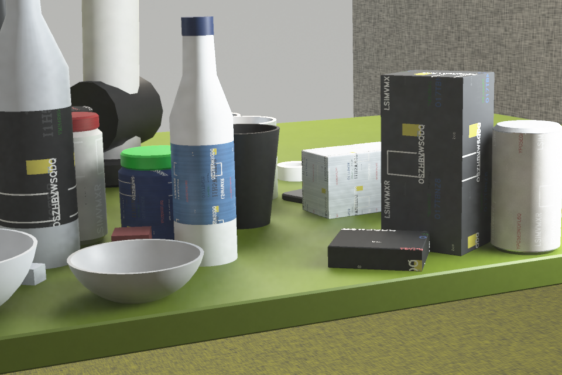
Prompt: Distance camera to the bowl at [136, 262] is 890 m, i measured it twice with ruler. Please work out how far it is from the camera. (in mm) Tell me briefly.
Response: That 890 m doesn't fit this picture. I'd estimate 891 millimetres.

